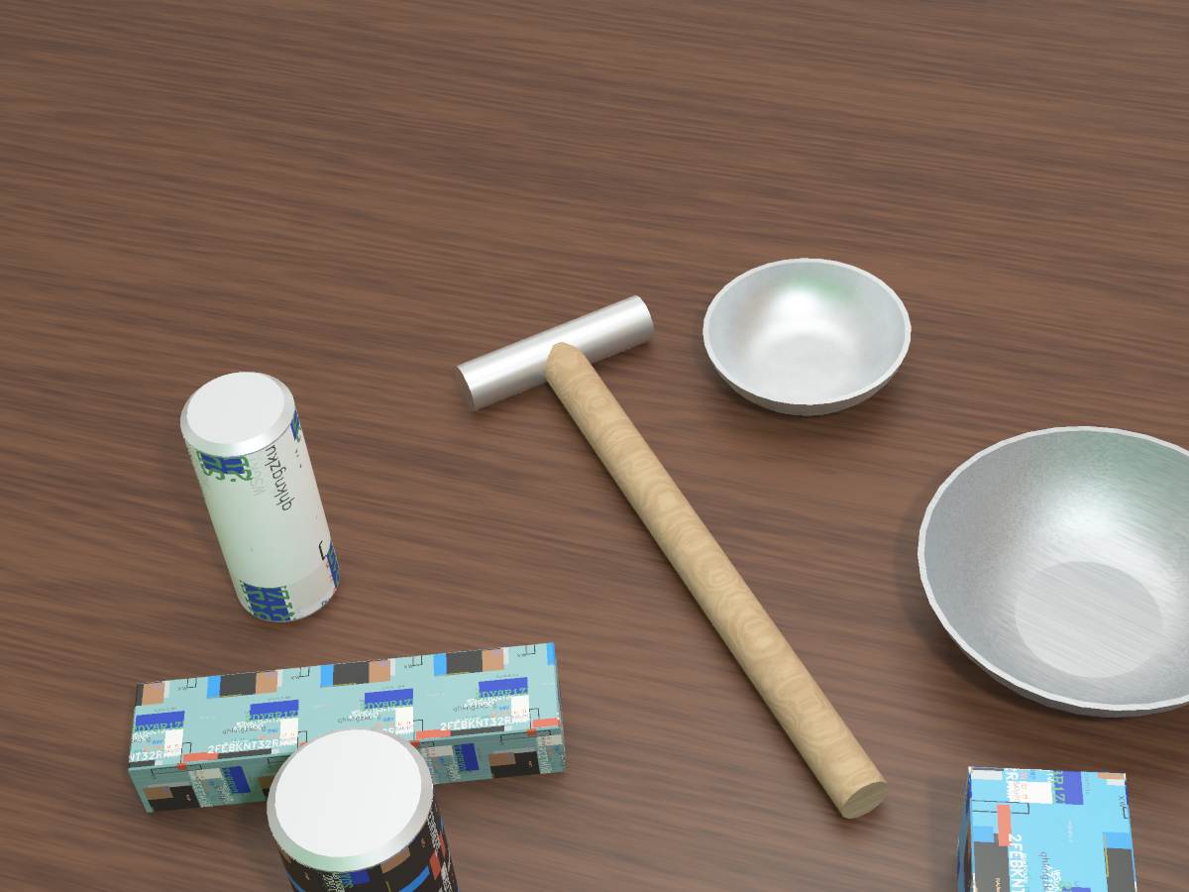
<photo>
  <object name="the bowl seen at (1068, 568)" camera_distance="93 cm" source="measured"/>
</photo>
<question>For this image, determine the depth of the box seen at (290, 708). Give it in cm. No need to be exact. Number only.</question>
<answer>87</answer>
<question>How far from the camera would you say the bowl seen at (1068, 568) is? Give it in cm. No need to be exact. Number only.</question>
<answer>93</answer>
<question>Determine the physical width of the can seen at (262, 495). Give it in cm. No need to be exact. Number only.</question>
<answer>5</answer>
